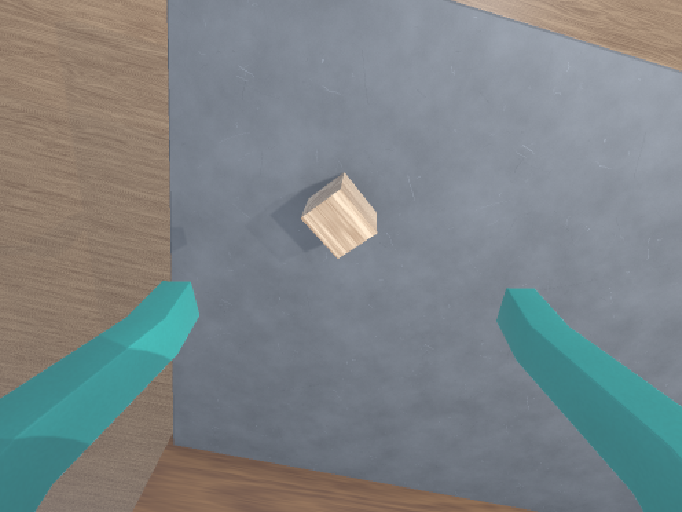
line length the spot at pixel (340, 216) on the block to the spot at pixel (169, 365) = 1.386 m
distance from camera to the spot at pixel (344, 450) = 0.602 m
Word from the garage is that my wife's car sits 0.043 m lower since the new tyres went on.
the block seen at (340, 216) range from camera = 0.326 m
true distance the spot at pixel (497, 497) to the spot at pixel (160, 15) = 1.232 m
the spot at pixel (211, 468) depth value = 0.609 m
